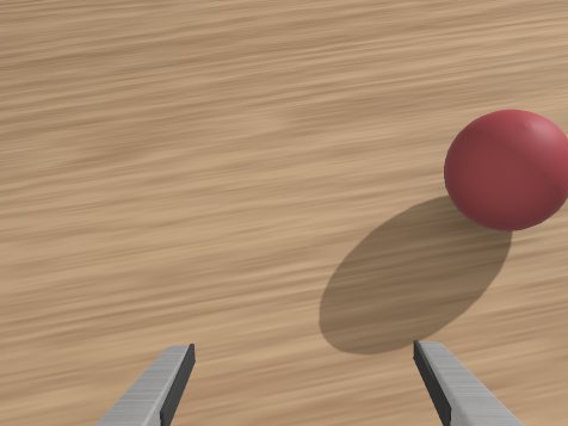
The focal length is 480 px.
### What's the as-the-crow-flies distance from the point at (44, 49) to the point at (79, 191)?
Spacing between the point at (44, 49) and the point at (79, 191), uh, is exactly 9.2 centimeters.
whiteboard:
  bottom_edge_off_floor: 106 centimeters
9.2 centimeters

